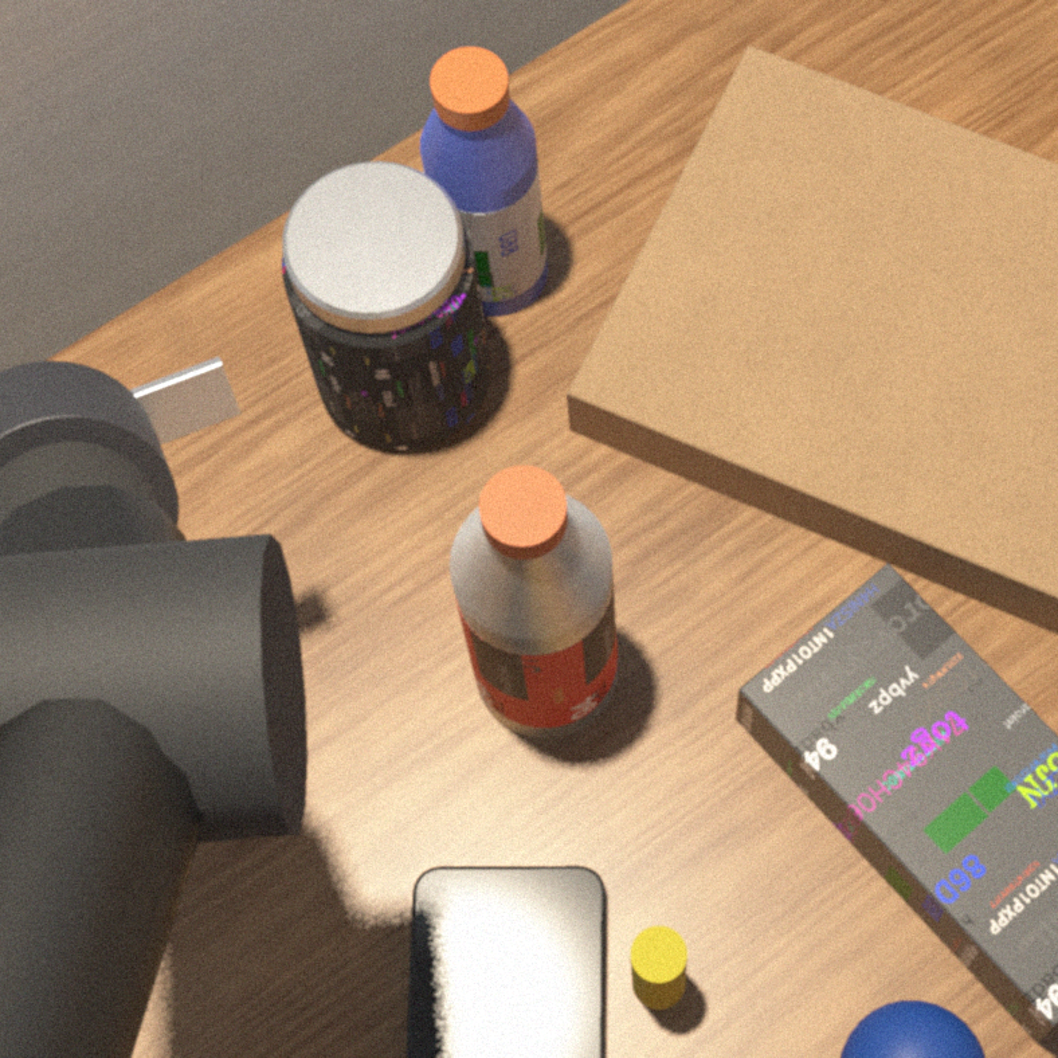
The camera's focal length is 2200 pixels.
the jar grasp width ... 7.3cm
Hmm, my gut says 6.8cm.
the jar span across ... 7.3cm
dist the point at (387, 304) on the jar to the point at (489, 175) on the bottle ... 7.3cm
